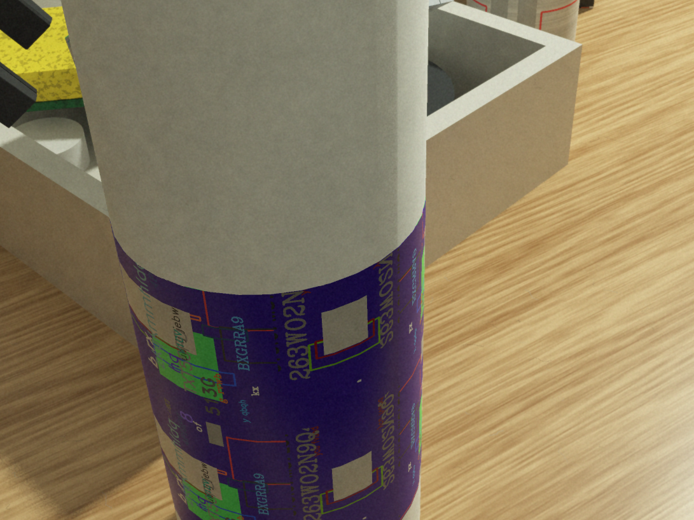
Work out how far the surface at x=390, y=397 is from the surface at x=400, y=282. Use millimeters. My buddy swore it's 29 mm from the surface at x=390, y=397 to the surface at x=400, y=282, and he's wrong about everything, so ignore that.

~40 mm

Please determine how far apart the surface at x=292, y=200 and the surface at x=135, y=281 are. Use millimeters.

~59 mm

